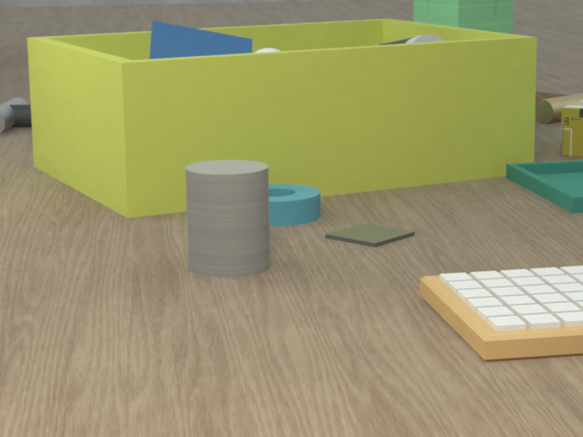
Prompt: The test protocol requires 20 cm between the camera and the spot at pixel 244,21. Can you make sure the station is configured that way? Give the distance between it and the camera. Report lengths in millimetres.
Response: 2992 mm.

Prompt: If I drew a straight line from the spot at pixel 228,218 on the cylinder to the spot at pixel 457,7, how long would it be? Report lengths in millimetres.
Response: 579 mm.

